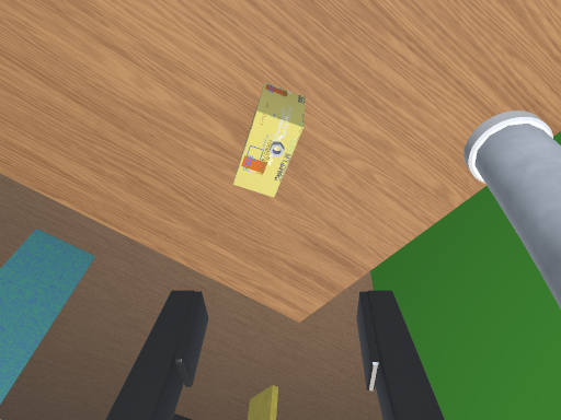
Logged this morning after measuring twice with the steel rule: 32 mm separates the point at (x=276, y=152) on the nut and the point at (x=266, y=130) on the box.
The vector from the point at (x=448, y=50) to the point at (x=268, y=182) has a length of 300 mm.
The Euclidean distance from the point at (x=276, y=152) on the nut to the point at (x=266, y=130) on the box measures 32 mm.
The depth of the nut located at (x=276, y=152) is 485 mm.
